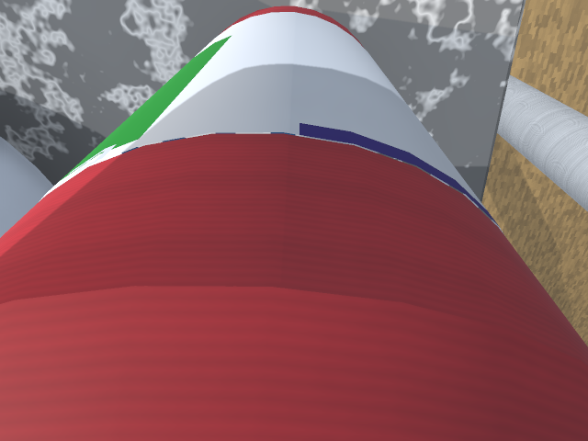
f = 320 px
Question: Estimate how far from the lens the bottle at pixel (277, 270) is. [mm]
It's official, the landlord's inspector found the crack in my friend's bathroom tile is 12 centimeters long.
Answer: 14 mm

